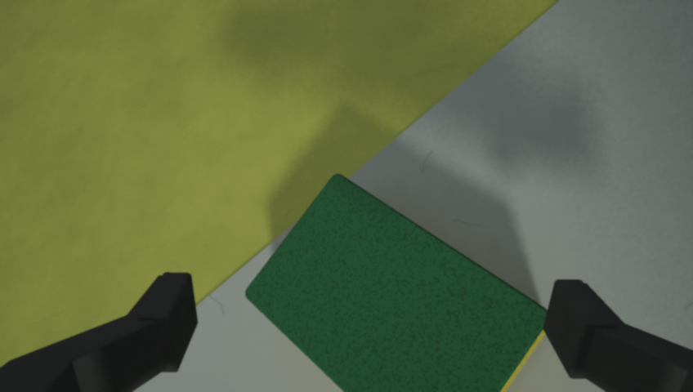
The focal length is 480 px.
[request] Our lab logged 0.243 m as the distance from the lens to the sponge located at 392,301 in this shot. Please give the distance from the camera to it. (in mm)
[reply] 243 mm
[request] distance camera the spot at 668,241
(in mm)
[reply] 251 mm
